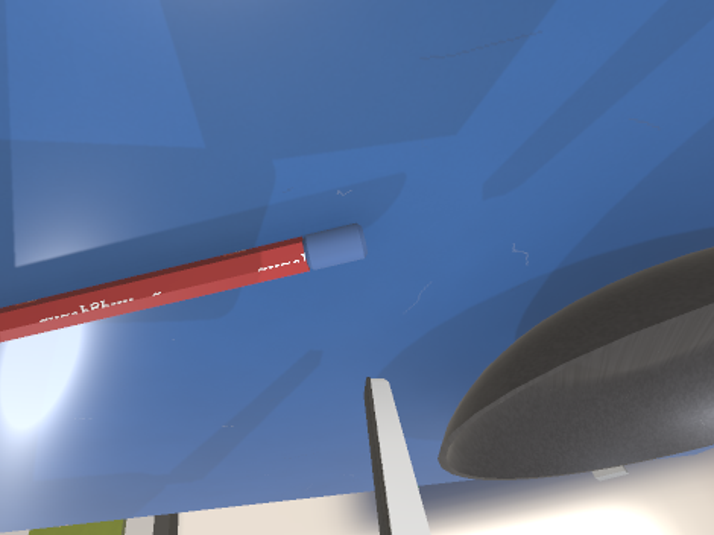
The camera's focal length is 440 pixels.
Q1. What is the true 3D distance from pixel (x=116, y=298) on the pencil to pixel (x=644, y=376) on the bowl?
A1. 22.2 cm.

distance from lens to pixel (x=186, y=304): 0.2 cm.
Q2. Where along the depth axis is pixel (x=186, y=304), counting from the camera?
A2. That 0.2 cm doesn't fit this picture. I'd estimate 11.5 cm.

